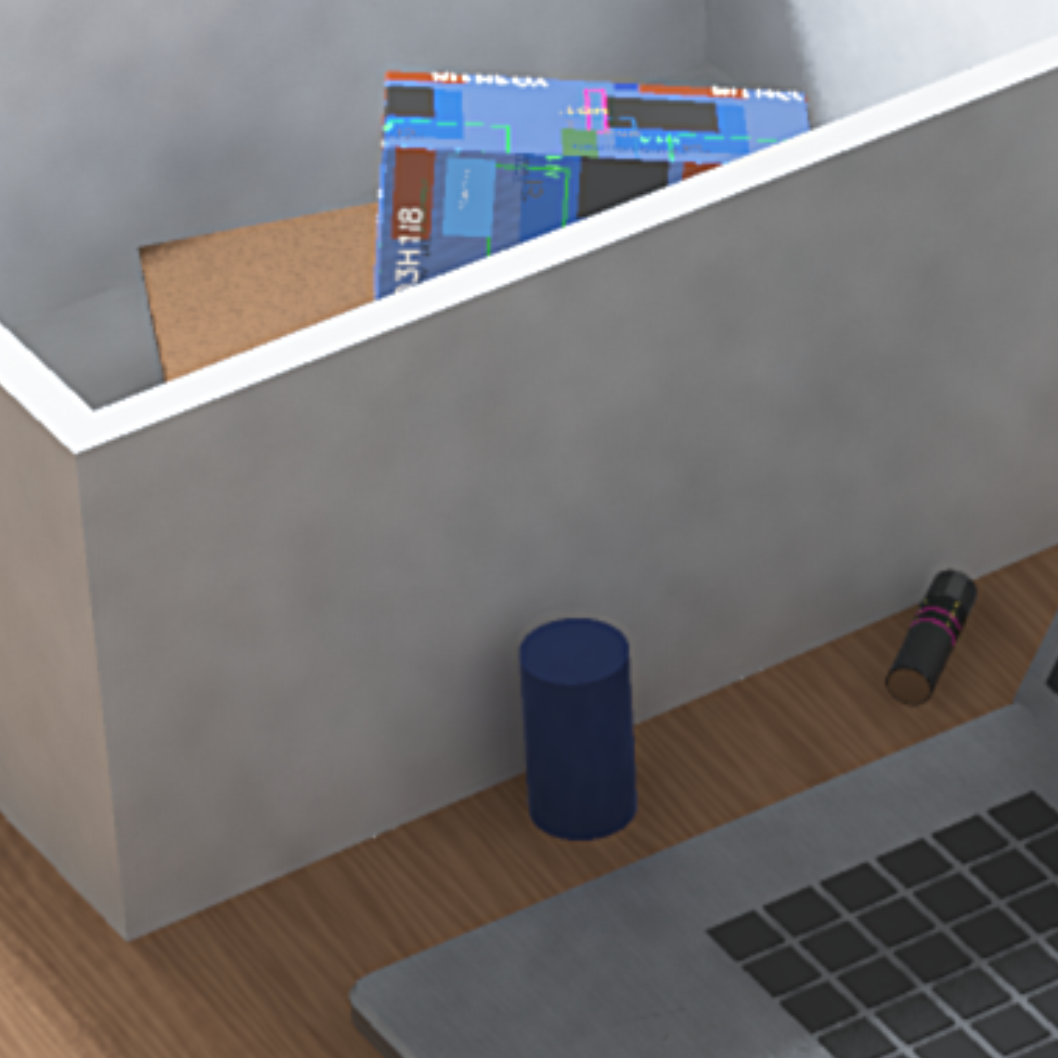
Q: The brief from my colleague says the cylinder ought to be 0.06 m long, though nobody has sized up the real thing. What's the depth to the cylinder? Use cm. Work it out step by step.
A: True size ≈ 6.4 cm
Edge pixels: (571, 618), (585, 838)
Apparent size = √((585 − 571)² + (838 − 618)²) = 220 px
Focal length ≈ 7360 px
Distance from the camera = focal length × true size / apparent size = 7360 × 6.4 / 220 = 214.1 cm
